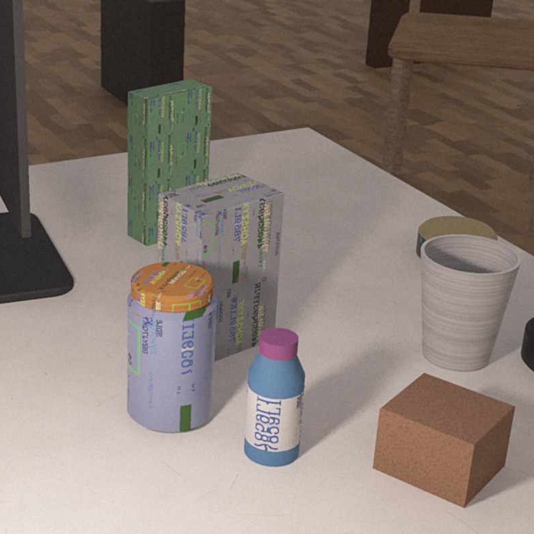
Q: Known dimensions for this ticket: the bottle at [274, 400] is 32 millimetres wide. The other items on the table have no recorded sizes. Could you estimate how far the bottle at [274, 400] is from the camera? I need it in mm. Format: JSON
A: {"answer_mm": 647}
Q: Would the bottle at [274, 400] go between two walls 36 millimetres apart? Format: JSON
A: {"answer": true}
